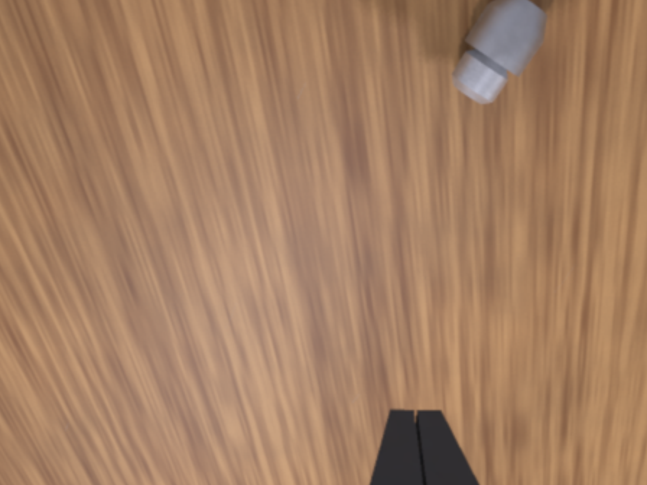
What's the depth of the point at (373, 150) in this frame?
~222 millimeters
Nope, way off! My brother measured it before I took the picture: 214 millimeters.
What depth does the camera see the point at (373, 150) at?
214 millimeters
